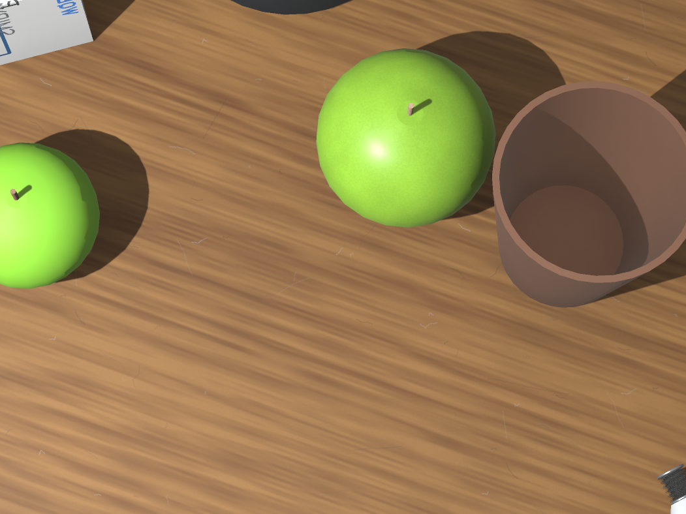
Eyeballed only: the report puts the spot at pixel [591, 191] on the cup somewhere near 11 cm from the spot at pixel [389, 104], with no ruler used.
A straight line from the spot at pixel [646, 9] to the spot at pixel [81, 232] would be 30 cm long.
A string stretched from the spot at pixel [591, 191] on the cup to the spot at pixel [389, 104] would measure 12 cm.
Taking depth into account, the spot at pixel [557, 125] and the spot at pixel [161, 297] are 20 cm apart.
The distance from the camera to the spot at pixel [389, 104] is 86 cm.
